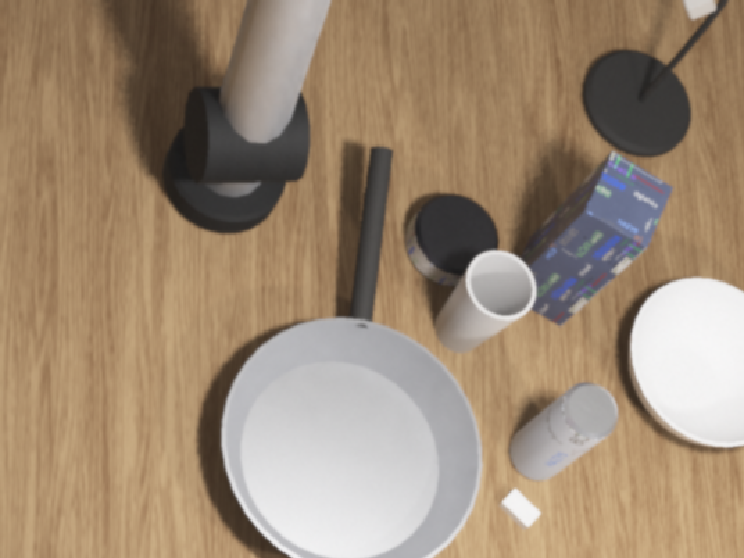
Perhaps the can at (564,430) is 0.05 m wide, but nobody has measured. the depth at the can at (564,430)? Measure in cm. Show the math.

Real size ≈ 5.2 cm
Opposite edges: (545, 408), (580, 454)
Apparent size = √((580 − 545)² + (454 − 408)²) = 58 px
Focal length ≈ 1910 px
Depth = focal length × real size / apparent size = 1910 × 5.2 / 58 = 171.2 cm
